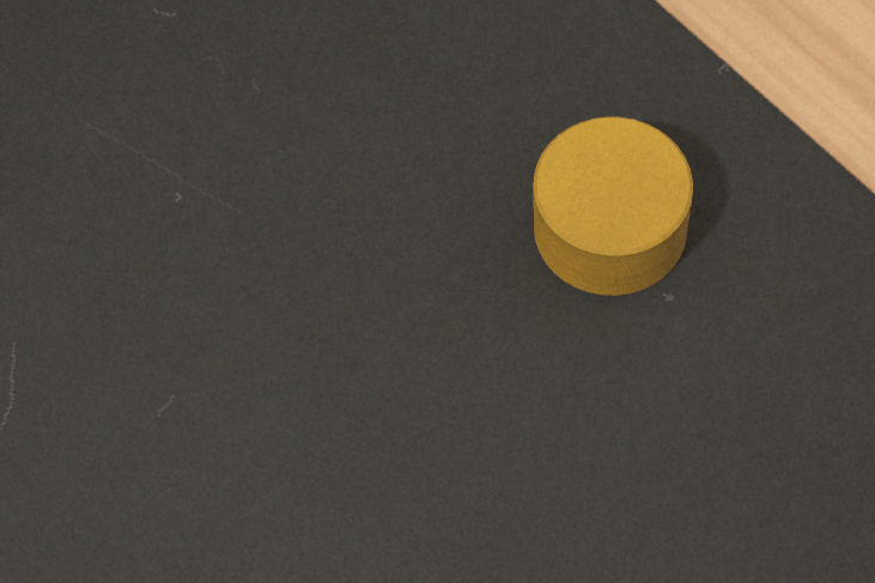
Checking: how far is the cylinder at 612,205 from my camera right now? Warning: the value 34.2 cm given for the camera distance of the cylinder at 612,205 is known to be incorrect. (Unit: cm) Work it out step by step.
True size ≈ 3.6 cm
Edges: (534, 206), (690, 206)
Size in pixels = 690 - 534 = 156 px
Focal length ≈ 1820 px
Depth = focal length * true size / size in pixels = 1820 * 3.6 / 156 = 42.0 cm
